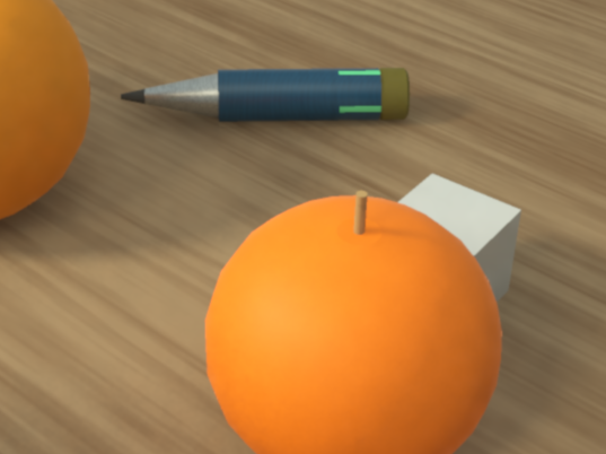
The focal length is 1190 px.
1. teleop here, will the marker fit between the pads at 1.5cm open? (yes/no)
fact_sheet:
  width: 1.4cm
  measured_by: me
yes
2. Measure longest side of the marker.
8cm end to end.
